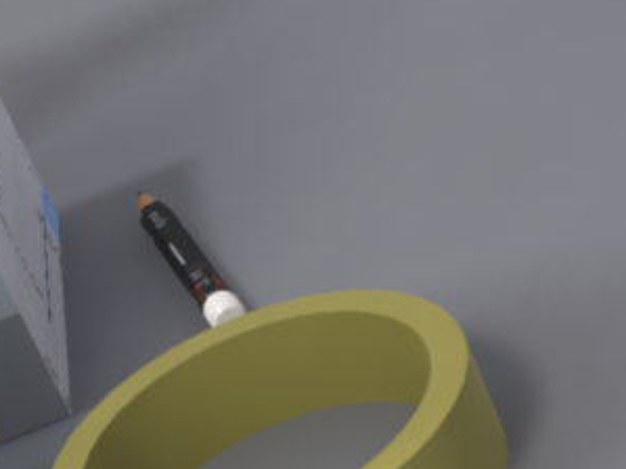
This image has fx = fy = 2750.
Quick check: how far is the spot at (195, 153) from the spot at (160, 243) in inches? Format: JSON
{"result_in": 2.3}
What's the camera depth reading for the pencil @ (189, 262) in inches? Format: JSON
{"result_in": 26.1}
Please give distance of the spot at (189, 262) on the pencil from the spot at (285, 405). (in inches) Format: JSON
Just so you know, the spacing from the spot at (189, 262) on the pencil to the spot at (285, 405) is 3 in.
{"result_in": 3}
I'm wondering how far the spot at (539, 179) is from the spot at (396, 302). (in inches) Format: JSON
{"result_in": 3.5}
